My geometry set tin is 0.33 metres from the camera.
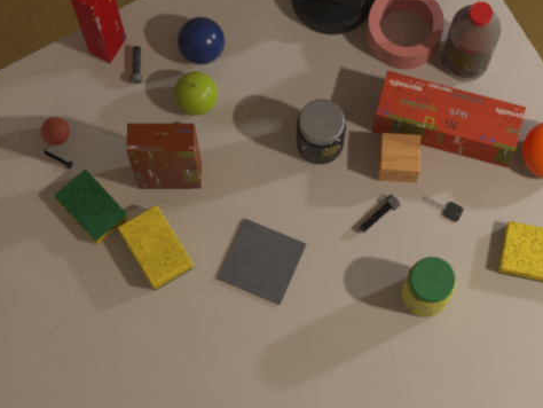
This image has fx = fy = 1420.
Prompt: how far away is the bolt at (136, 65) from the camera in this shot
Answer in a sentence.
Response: It's about 1.99 metres away.

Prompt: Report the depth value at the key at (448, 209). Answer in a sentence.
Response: Its depth is about 1.94 metres.

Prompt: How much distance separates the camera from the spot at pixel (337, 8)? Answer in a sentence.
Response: The depth is 1.98 metres.

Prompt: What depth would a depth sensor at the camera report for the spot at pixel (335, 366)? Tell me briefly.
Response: Depth: 1.88 metres.

